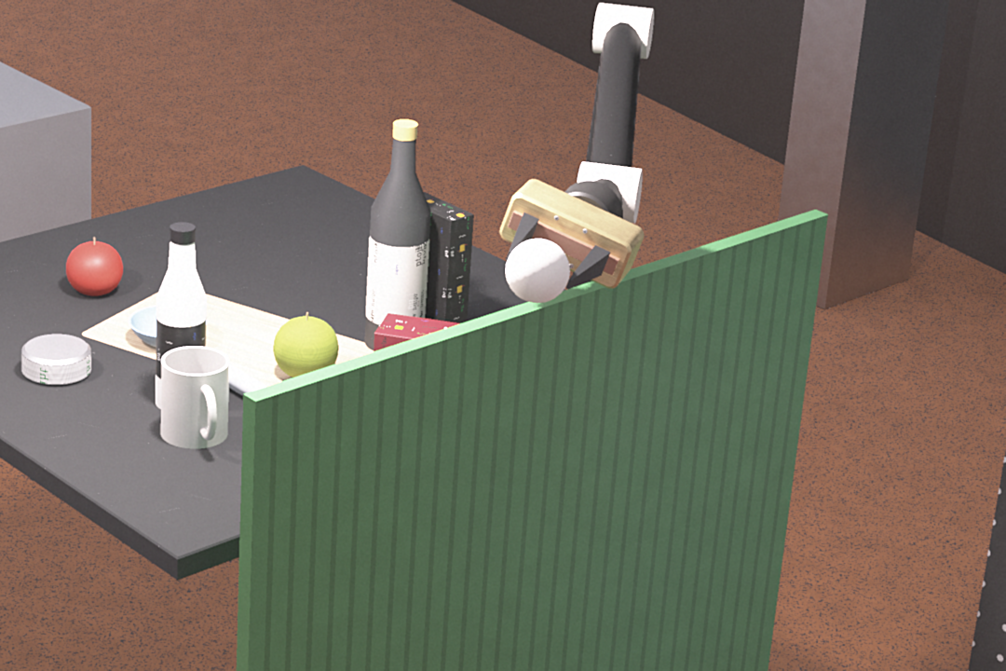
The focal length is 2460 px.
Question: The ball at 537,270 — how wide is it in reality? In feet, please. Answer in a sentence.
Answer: For the ball at 537,270, the width is 0.2 ft.

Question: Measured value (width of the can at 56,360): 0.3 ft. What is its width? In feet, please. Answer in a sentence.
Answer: Edge to edge, the can at 56,360 spans 0.3 ft.

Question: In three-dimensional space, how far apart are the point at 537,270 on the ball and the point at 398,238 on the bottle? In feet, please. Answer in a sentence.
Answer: The direct distance between the point at 537,270 on the ball and the point at 398,238 on the bottle works out to 2 ft.

